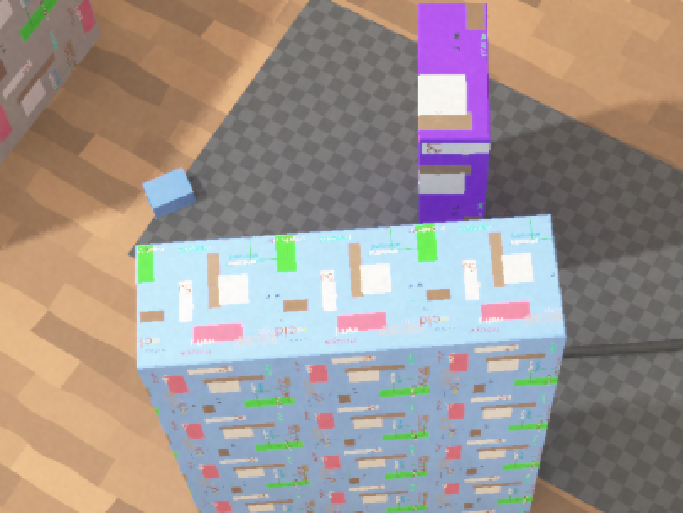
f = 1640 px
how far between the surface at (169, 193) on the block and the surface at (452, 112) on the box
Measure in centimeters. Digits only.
24.4
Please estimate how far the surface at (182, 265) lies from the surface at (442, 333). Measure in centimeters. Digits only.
11.8
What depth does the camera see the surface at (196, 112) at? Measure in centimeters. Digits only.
106.5
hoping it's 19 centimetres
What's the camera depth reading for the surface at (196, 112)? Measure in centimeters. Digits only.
106.5
